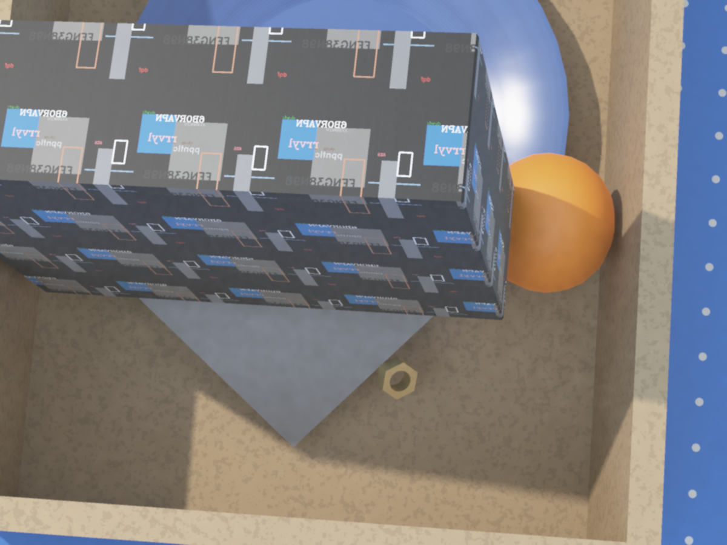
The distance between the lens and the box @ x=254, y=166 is 56 cm.
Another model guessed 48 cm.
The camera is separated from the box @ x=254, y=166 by 56 cm.
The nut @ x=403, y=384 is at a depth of 75 cm.
